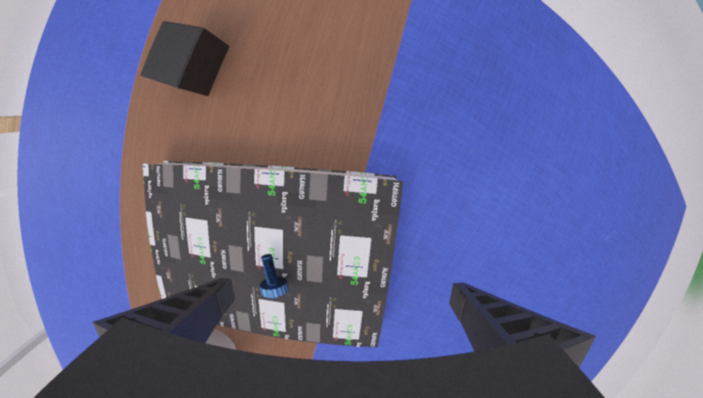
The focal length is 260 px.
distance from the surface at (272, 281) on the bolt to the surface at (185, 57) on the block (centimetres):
15.7
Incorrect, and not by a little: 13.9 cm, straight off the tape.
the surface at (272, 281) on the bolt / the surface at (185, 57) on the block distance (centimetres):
13.9
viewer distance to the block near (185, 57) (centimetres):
11.2
